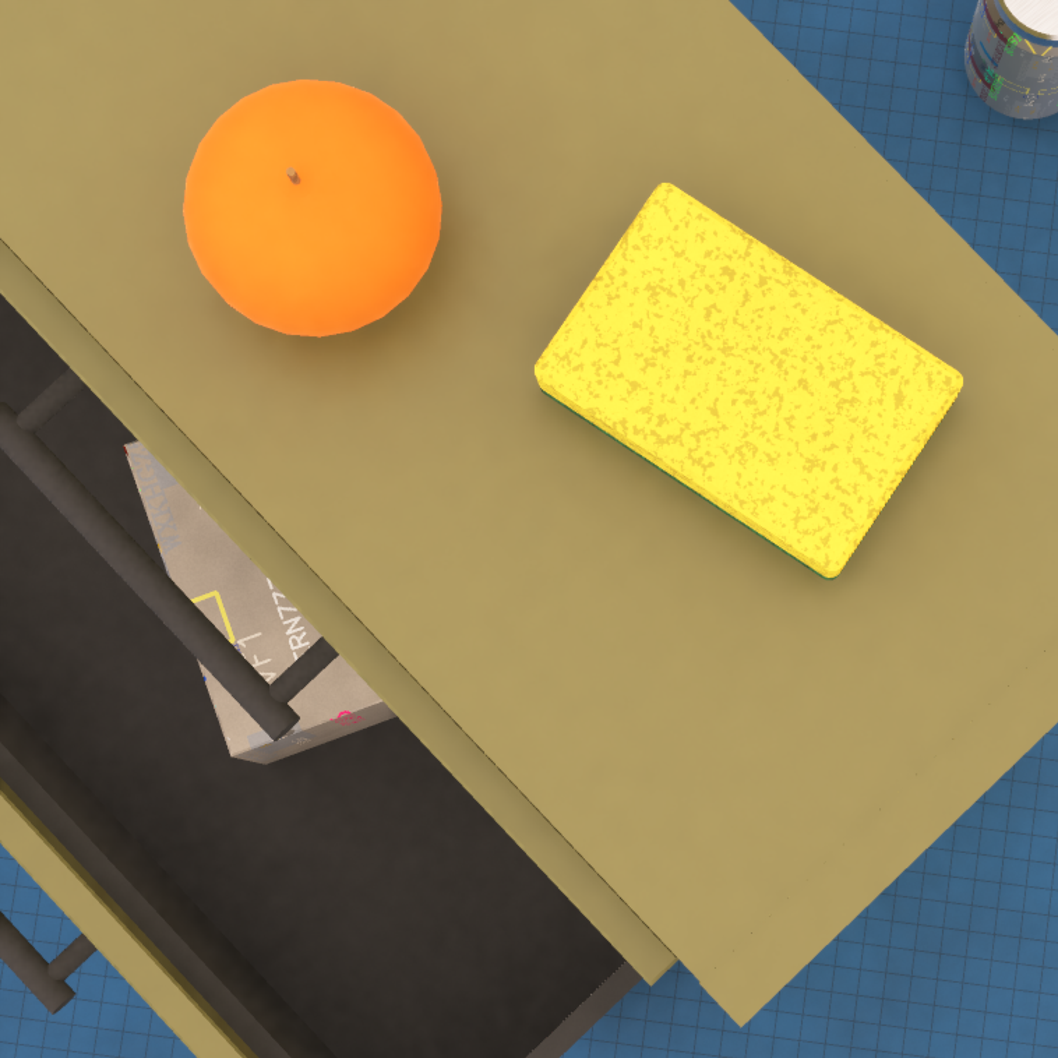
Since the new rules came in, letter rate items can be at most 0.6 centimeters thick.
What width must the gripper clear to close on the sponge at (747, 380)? 7 centimeters.
